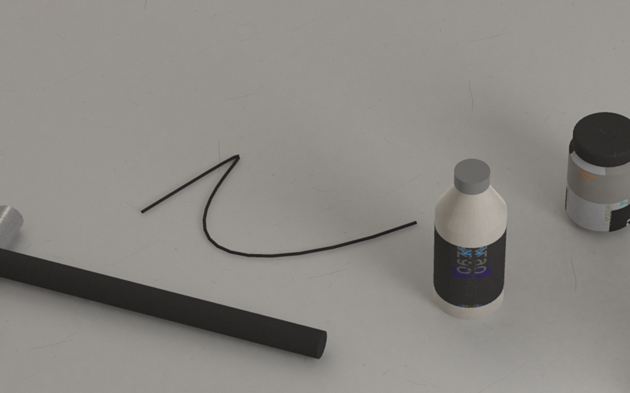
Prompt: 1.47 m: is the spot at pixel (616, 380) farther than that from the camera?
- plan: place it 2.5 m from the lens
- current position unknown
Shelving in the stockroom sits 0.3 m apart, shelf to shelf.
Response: yes

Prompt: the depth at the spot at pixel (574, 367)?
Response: 2.13 m

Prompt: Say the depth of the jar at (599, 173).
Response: 2.18 m

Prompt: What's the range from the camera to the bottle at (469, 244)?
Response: 2.1 m

